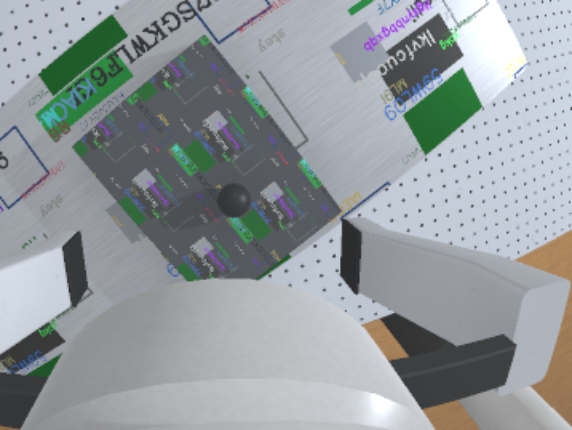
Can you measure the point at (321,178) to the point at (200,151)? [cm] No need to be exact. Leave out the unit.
12
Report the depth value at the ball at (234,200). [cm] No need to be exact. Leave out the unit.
29
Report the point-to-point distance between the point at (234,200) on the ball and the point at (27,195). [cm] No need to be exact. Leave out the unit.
19
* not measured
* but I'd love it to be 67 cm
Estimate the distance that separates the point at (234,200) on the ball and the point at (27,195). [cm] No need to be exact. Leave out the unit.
19
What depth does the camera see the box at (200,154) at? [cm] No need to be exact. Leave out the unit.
30
